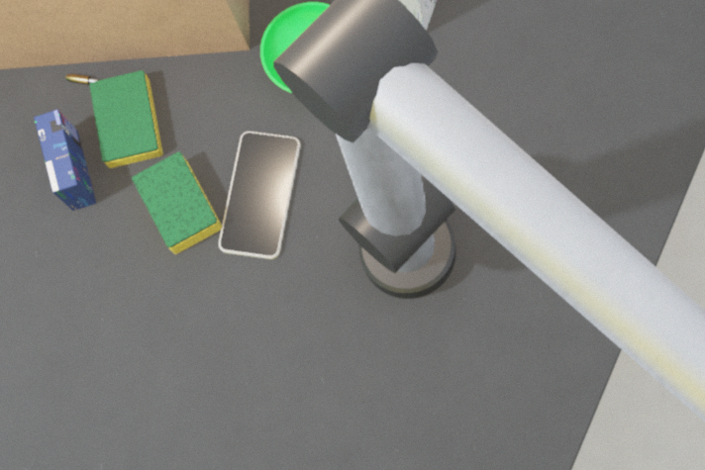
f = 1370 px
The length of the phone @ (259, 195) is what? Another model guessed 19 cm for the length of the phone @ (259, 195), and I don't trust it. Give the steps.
Distance ≈ 150.7 cm
Endpoints: (247, 256), (271, 134)
Apparent size = √((271 - 247)² + (256 - 134)²) = 124 px
Real size = distance × apparent size / focal length = 150.7 × 124 / 1370 = 13.6 cm
